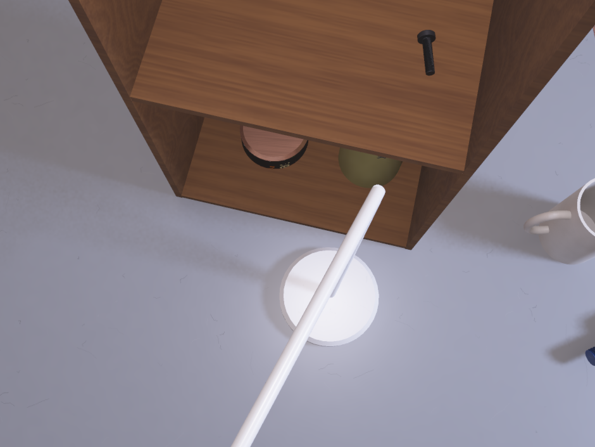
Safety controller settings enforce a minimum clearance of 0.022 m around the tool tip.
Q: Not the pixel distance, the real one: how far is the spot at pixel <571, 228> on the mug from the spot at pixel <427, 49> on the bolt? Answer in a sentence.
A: The direct distance between the spot at pixel <571, 228> on the mug and the spot at pixel <427, 49> on the bolt works out to 0.297 m.
